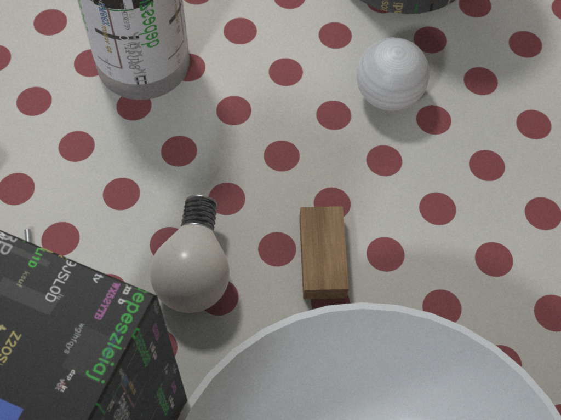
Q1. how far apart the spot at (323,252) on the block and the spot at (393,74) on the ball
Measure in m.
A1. Estimated: 0.103 meters.

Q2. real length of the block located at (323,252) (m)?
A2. Maybe 0.048 meters.

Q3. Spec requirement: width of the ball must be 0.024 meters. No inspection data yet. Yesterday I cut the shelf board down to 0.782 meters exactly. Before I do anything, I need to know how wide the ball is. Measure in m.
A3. Close to 0.039 meters.

